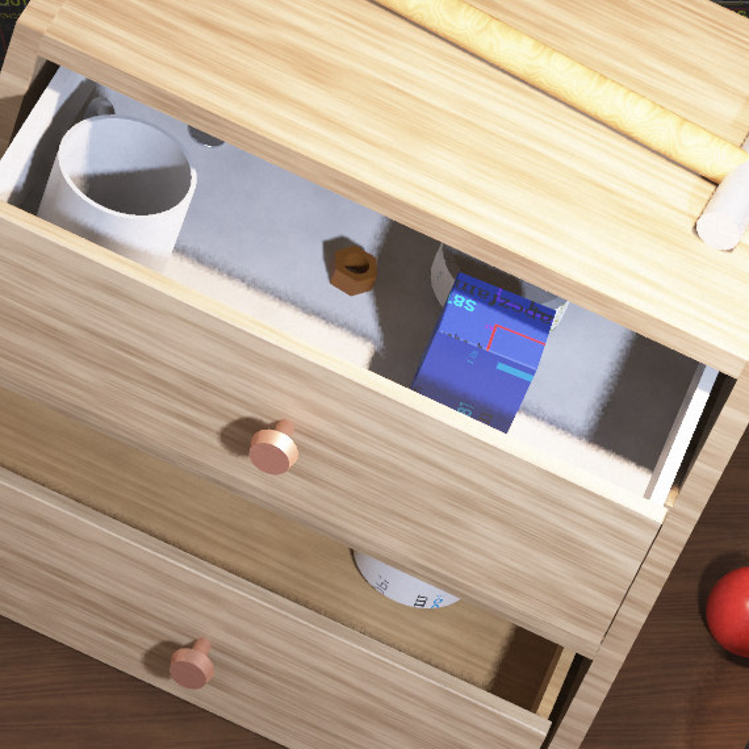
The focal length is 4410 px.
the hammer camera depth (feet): 8.5
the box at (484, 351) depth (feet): 8.3
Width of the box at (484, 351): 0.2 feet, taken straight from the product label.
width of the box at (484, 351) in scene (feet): 0.2
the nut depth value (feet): 8.4
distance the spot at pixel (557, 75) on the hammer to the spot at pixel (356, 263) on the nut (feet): 0.6
